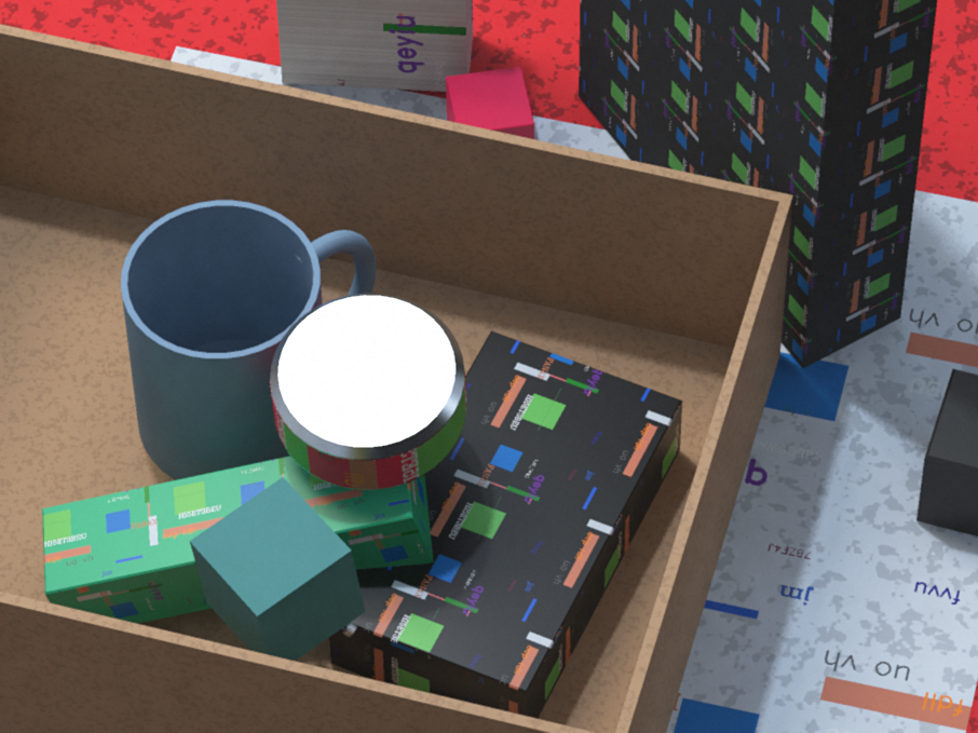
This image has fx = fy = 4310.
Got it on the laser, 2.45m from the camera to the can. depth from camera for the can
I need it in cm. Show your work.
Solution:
Depth = 245.0 cm (from the question)
Answer: 245.0 cm
